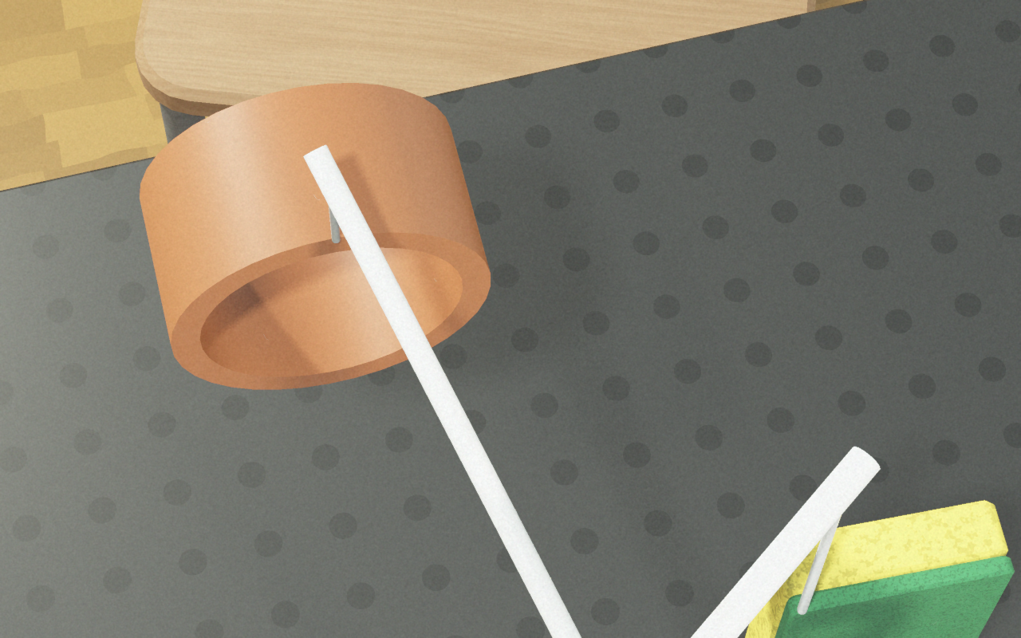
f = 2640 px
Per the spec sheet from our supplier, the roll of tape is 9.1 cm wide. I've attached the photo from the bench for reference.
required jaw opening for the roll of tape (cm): 9.1
